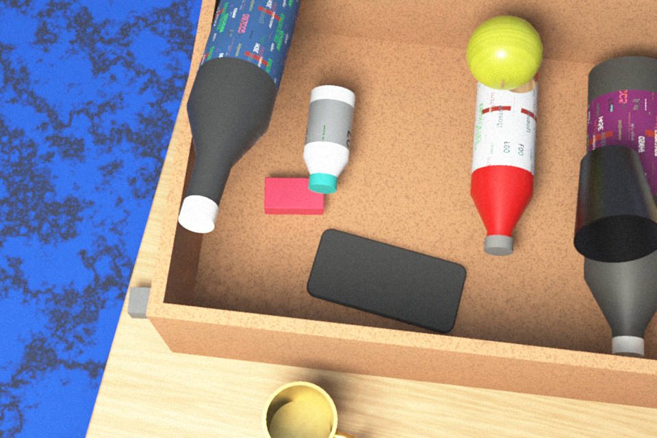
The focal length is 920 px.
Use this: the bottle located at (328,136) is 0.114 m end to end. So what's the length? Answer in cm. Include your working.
Physical size: about 11.4 cm (as stated)
Answer: 11.4 cm
